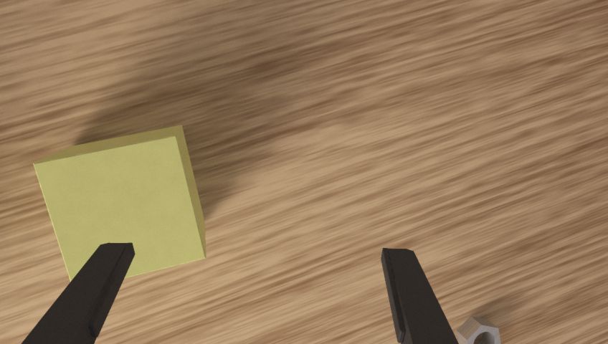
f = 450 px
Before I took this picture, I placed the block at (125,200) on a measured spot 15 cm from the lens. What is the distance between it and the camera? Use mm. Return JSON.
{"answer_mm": 150}
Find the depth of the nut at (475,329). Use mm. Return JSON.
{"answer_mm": 235}
